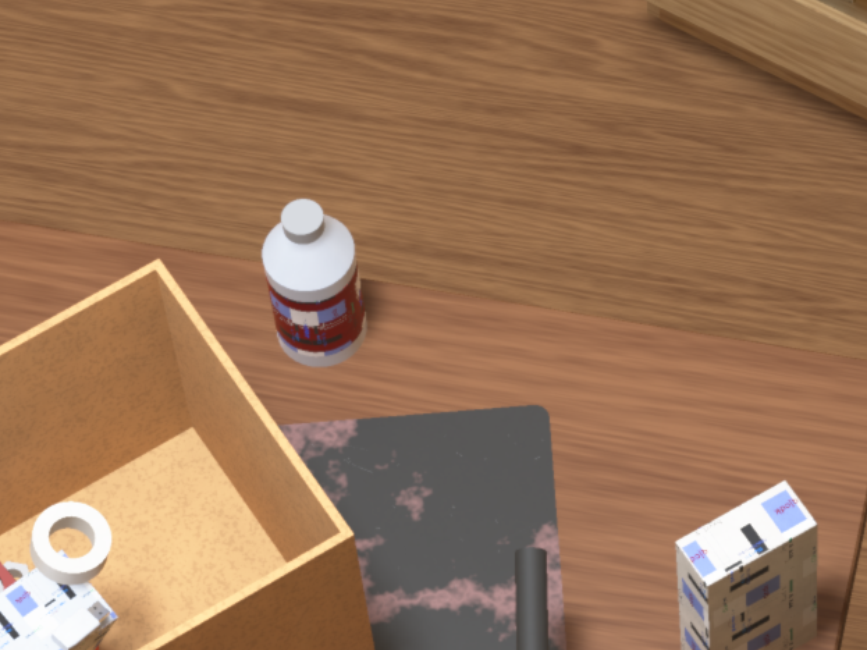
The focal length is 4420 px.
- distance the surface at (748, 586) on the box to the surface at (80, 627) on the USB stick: 0.45 m
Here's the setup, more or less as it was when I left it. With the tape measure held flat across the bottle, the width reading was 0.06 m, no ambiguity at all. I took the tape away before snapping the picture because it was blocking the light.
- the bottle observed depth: 2.93 m
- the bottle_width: 0.06 m
